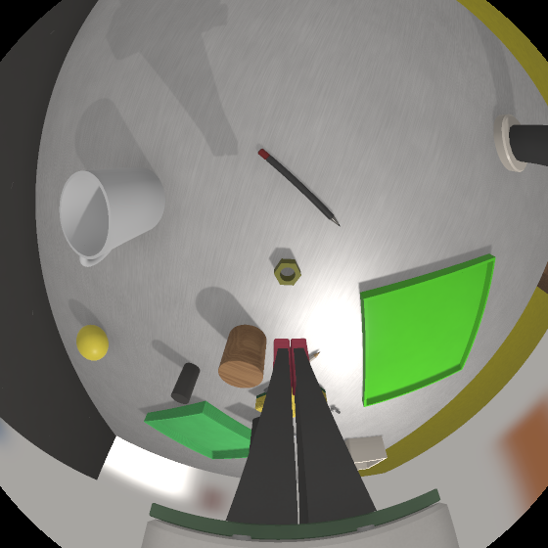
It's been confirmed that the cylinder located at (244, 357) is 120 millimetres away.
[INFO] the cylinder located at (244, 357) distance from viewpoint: 120 millimetres
